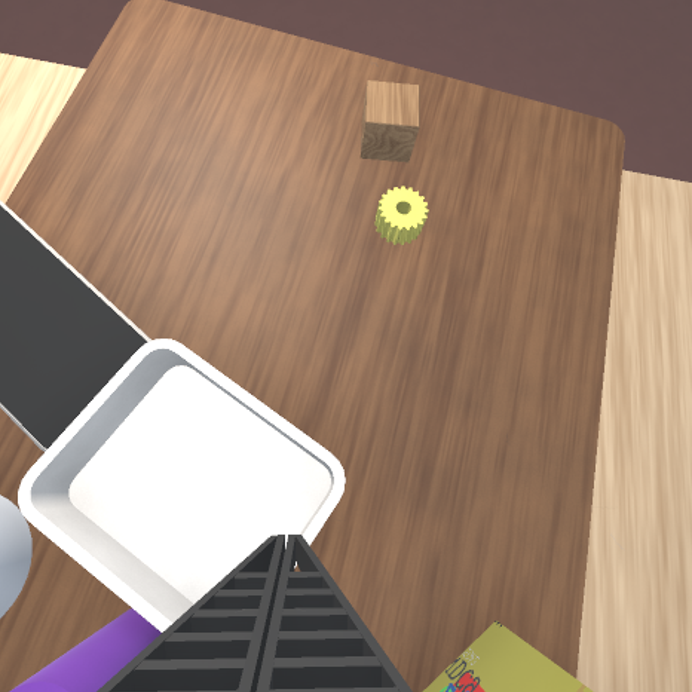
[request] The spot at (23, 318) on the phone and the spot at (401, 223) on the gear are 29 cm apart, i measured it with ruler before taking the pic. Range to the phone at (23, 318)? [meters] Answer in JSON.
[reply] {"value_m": 0.331}
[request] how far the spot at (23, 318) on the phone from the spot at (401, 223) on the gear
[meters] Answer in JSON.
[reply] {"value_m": 0.29}
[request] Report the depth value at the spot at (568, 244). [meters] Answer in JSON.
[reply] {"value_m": 0.395}
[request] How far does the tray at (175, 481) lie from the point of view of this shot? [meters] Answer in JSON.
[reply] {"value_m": 0.313}
